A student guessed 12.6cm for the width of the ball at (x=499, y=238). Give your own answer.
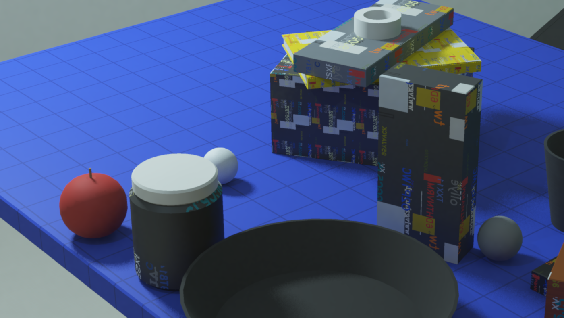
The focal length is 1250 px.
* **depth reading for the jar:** 111.8cm.
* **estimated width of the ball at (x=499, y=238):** 4.2cm.
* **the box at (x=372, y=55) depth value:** 132.1cm.
